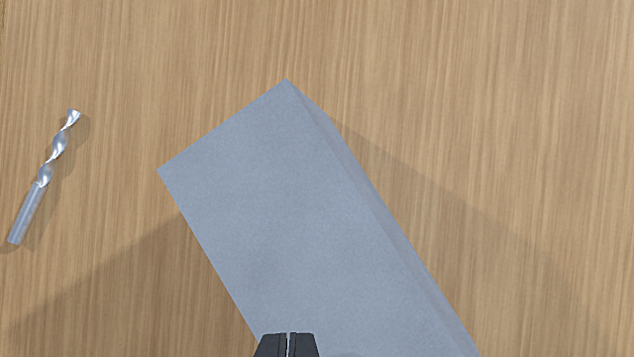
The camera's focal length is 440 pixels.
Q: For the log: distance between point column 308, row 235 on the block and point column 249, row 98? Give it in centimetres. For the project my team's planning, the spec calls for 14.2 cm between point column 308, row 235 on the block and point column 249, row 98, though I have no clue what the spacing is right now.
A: 12.1 cm.
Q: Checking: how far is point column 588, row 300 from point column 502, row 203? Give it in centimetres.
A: 6.1 cm.
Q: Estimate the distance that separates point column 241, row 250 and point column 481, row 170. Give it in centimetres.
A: 13.4 cm.
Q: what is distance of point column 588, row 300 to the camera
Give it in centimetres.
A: 21.6 cm.
